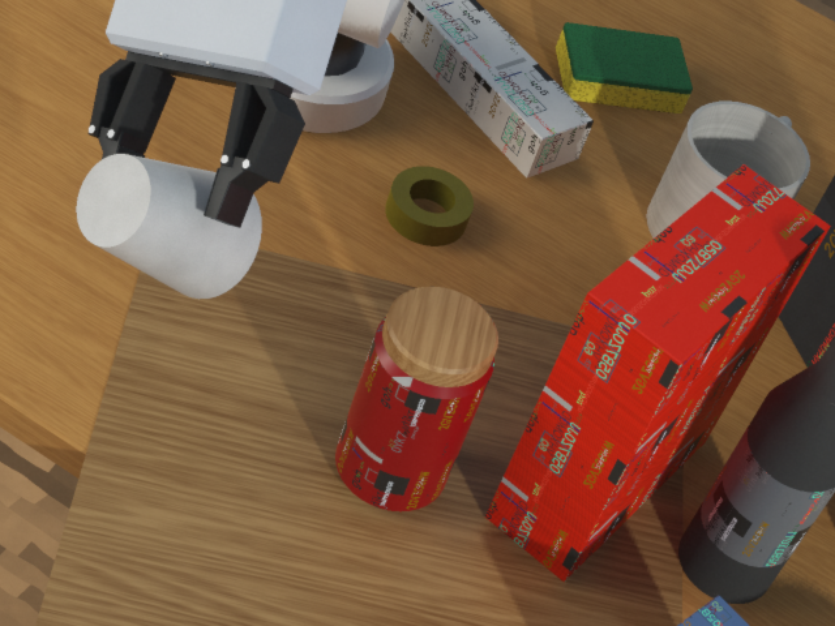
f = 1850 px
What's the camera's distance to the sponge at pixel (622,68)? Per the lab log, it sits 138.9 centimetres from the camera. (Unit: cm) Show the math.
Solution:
Depth ≈ 138.9 cm, as given
So the depth is 138.9 cm.
